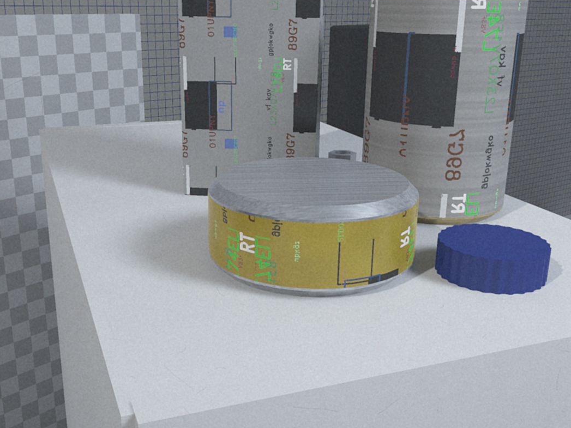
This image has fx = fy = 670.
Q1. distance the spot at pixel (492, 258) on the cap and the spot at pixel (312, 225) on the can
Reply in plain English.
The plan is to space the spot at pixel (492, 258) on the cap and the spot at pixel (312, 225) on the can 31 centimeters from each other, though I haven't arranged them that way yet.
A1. The distance from the spot at pixel (492, 258) on the cap to the spot at pixel (312, 225) on the can is 7 centimeters.

